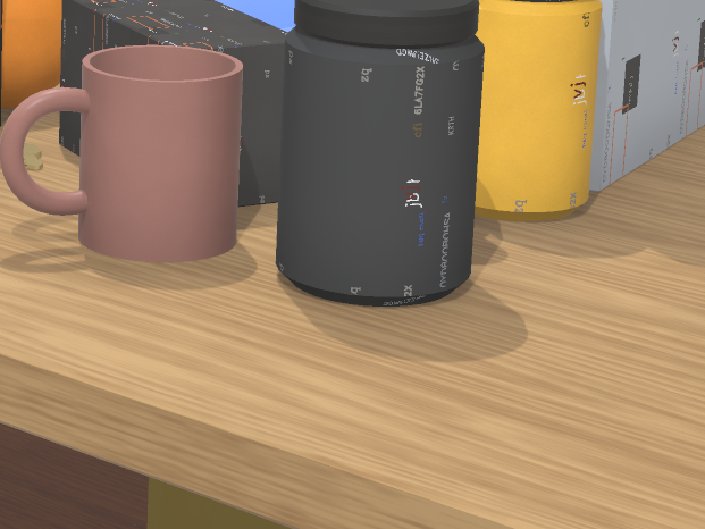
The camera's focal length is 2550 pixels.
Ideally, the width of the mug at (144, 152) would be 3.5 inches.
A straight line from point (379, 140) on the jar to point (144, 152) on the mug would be 4.3 inches long.
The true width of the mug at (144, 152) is 3.9 inches.
